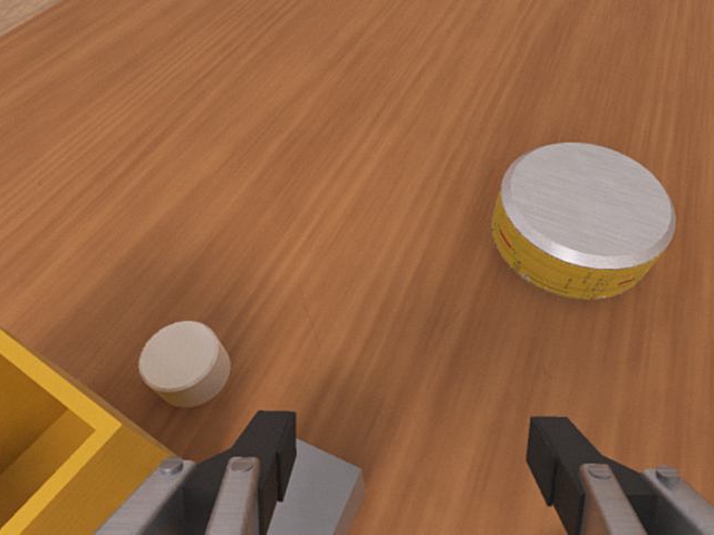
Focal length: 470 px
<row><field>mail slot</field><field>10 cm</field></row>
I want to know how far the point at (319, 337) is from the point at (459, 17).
31.6 cm

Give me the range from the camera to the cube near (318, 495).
15.2 cm

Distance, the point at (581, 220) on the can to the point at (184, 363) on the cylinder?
18.9 cm

